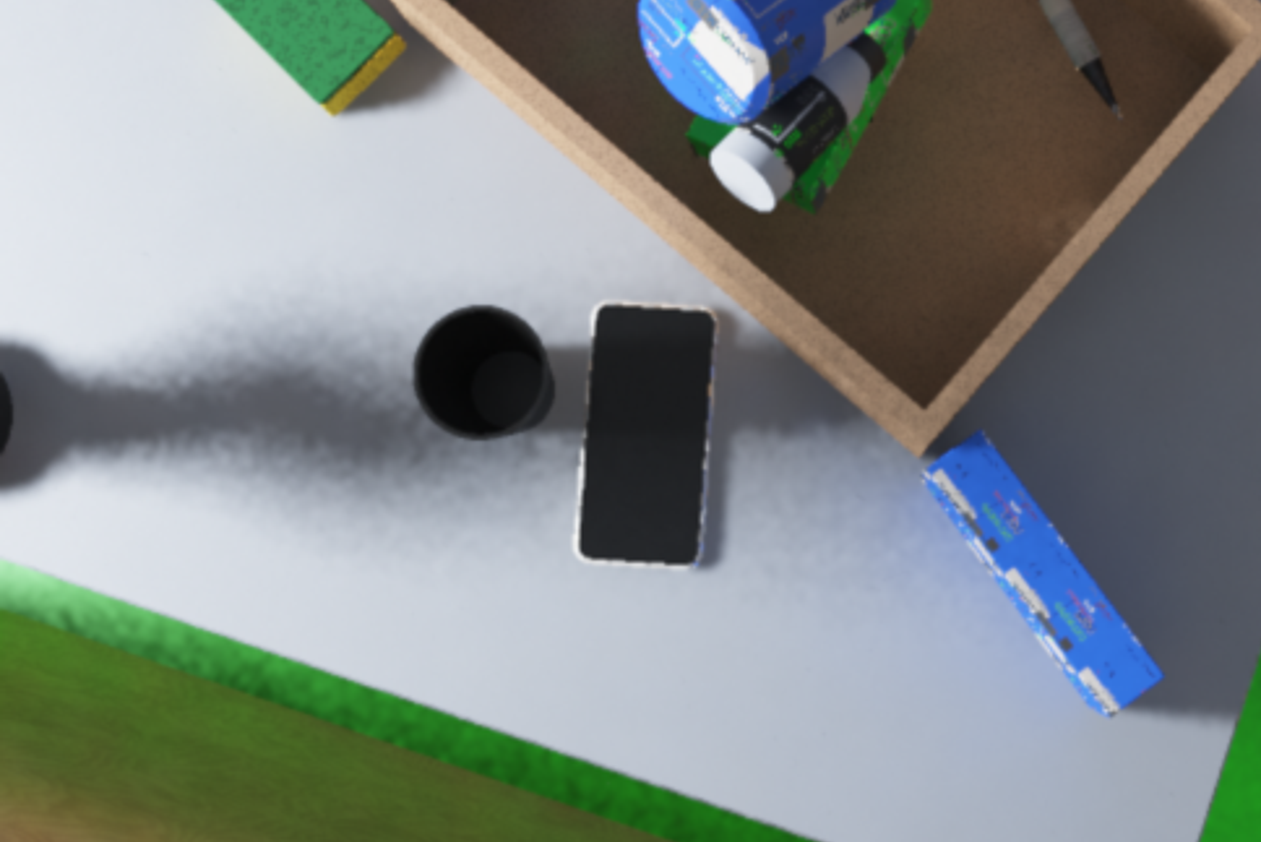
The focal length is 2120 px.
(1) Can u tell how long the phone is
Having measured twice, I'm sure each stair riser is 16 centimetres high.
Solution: 15.3 centimetres.
